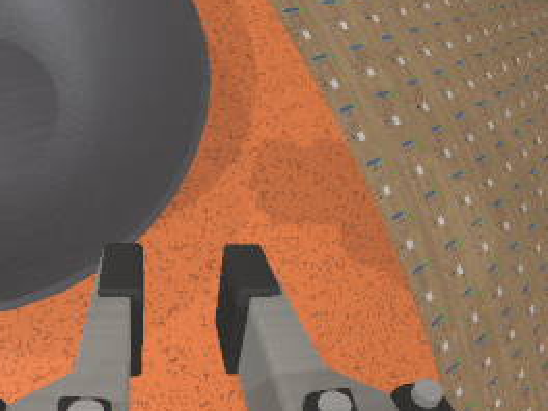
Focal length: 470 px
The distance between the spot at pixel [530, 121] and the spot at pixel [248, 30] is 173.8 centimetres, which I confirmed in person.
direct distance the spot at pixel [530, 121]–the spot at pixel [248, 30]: 173.8 centimetres.
